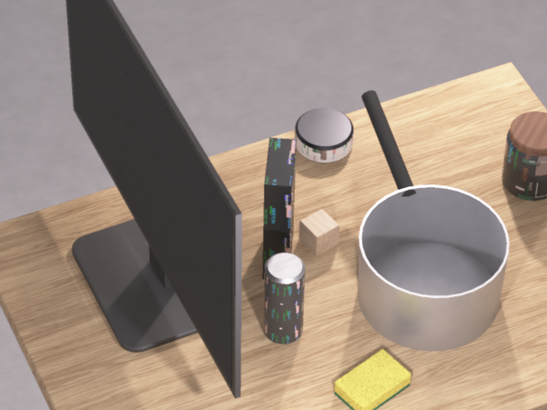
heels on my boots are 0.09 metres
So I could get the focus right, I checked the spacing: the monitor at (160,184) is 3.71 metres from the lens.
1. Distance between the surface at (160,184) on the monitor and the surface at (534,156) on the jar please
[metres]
0.73
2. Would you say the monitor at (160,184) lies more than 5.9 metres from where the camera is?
no
